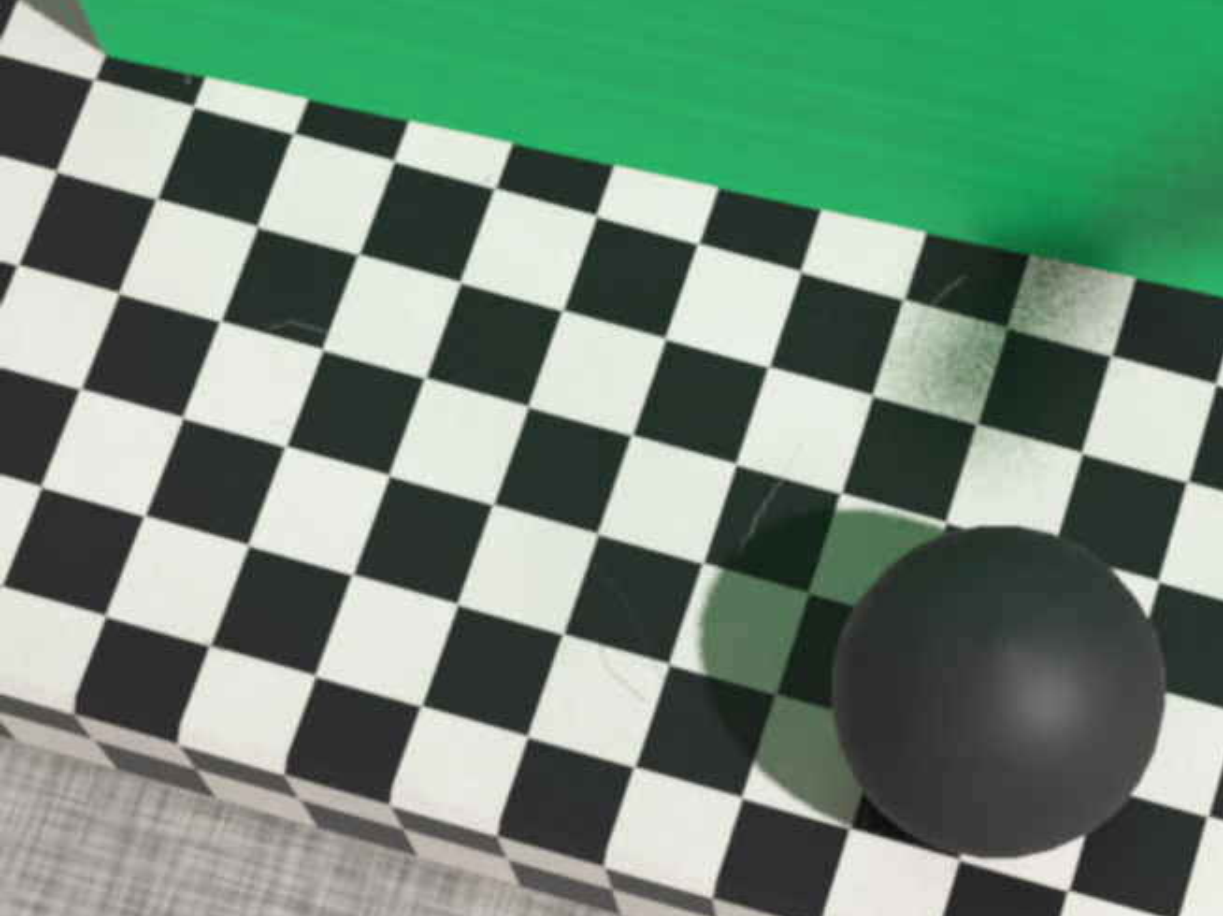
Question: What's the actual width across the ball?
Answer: Approx. 1.5 inches.

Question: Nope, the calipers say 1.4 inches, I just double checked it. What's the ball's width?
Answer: 1.4 inches.

